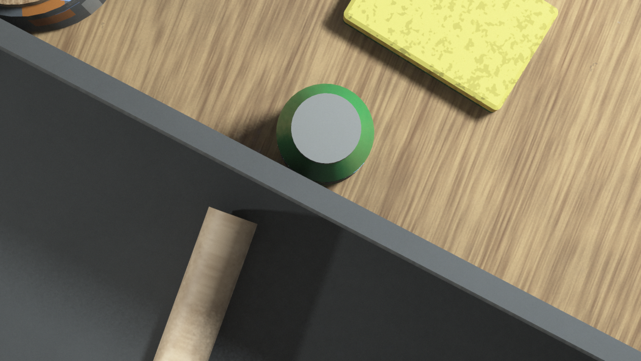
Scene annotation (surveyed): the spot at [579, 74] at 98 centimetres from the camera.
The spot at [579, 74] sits 98 centimetres from the camera.
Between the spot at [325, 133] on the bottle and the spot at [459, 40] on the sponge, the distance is 13 centimetres.
